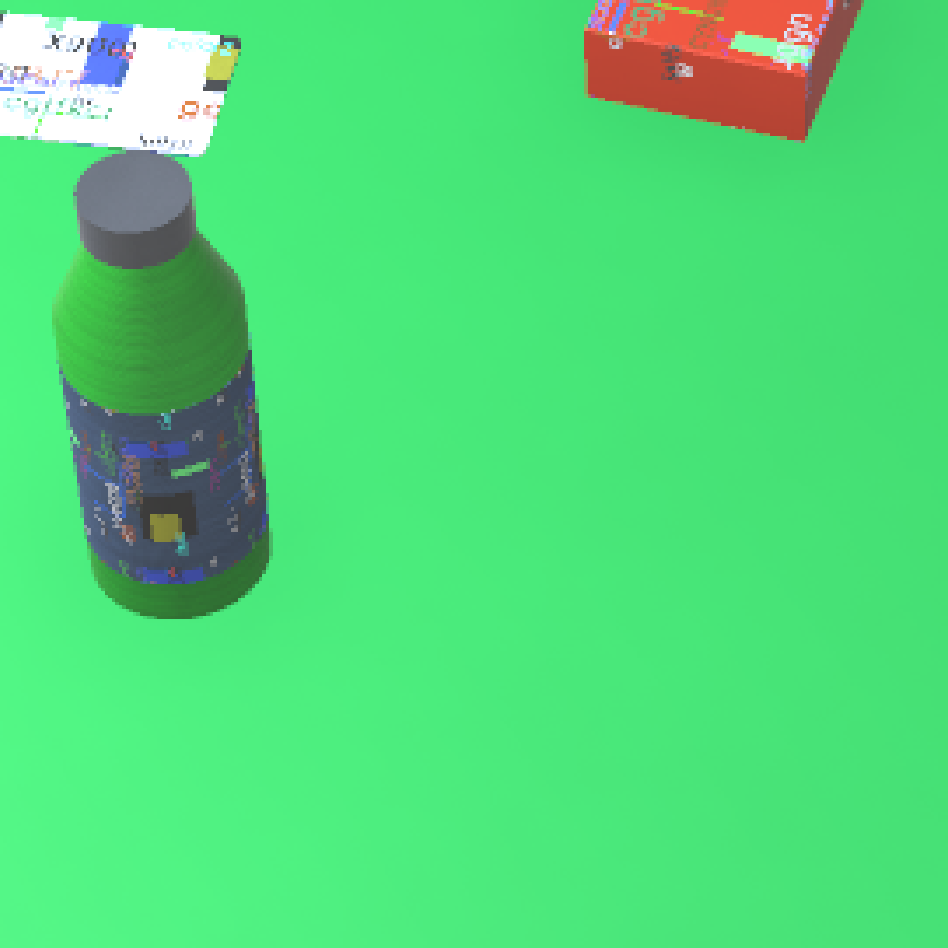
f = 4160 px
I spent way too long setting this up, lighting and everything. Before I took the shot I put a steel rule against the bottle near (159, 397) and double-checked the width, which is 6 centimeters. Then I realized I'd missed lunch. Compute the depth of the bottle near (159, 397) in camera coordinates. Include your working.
Actual span ≈ 6.0 cm (from the question)
Opposite edges: (63, 398), (250, 371)
Apparent span = √((250 - 63)² + (398 - 371)²) = 189 px
Distance from the camera = focal length · actual span / apparent span = 4160 · 6.0 / 189 = 132.1 cm
